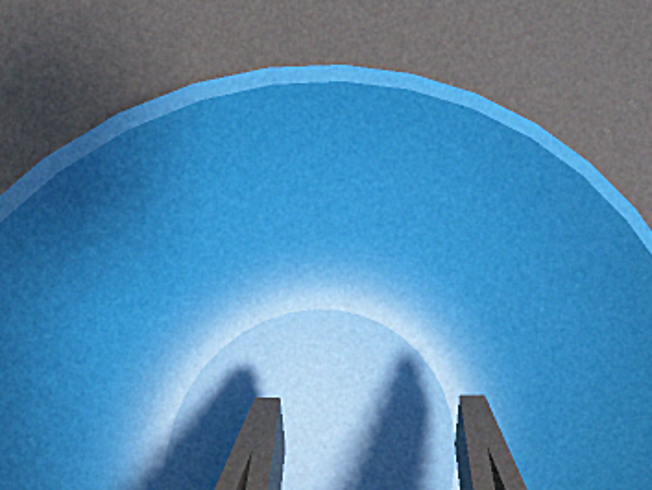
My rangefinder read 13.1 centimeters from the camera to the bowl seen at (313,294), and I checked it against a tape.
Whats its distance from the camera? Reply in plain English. Depth: 13.1 centimeters.
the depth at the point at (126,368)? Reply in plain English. Depth: 12.2 centimeters.
